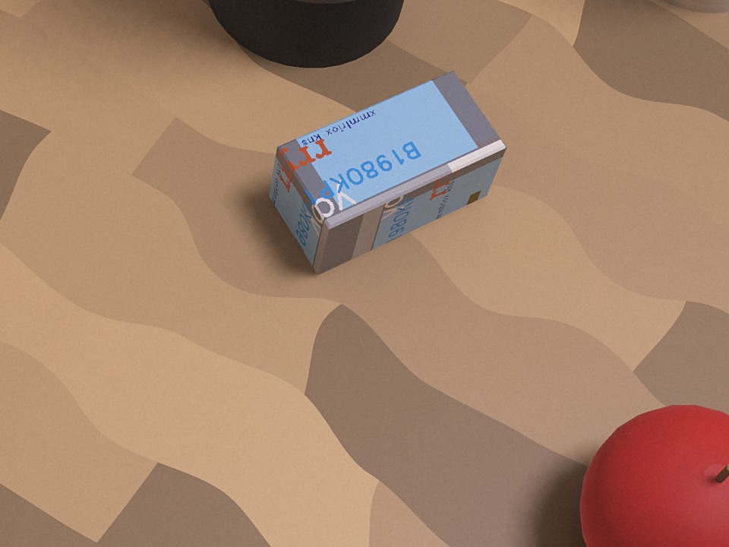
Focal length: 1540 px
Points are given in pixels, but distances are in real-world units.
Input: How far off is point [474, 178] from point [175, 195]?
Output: My estimate is 0.105 m.
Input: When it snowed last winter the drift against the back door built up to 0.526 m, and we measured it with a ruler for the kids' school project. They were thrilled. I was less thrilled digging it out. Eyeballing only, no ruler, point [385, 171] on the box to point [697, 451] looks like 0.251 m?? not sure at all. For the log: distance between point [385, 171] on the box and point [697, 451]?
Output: roughly 0.139 m
